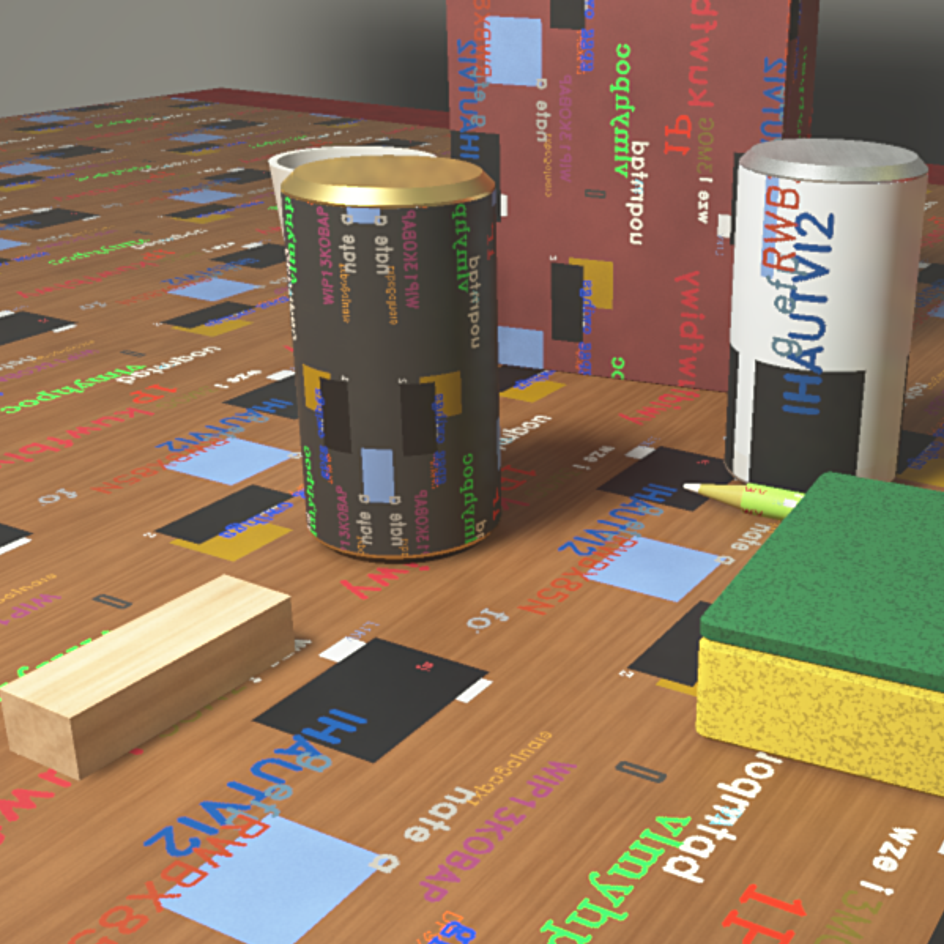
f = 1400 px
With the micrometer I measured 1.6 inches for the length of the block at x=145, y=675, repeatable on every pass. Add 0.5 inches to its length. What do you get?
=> It works out to 2.1 inches.
